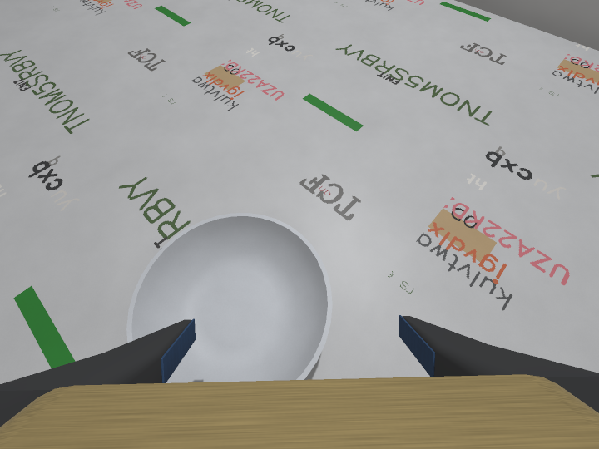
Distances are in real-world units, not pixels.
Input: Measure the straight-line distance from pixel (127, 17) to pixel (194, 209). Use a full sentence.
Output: Taking depth into account, pixel (127, 17) and pixel (194, 209) are 15.3 inches apart.
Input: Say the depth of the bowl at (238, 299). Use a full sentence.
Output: The distance from the camera to the bowl at (238, 299) is 7.8 inches.
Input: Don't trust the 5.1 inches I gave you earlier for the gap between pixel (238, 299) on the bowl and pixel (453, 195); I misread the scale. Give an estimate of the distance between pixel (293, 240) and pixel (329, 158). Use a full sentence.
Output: Taking depth into account, pixel (293, 240) and pixel (329, 158) are 4.4 inches apart.
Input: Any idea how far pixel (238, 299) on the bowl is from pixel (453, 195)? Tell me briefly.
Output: Pixel (238, 299) on the bowl and pixel (453, 195) are 8.4 inches apart.
